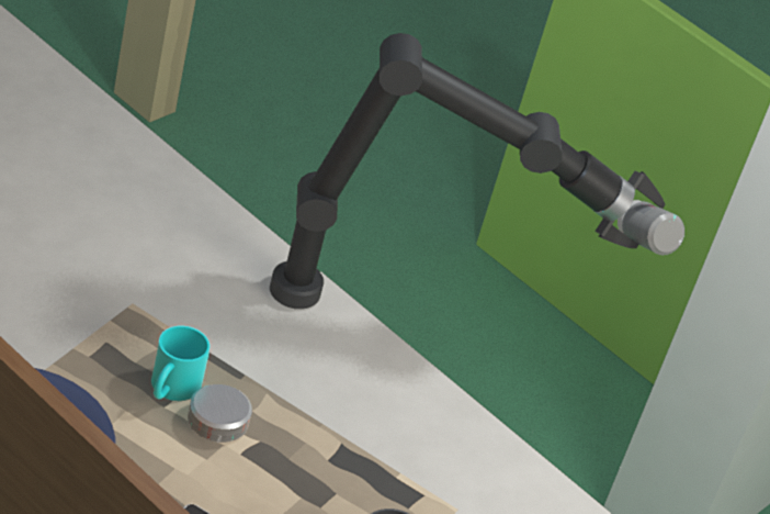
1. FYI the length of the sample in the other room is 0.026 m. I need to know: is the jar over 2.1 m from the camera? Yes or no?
yes
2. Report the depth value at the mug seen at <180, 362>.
about 2.79 m
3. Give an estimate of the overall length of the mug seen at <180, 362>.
about 0.1 m
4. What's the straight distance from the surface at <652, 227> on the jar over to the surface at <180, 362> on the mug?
about 0.7 m
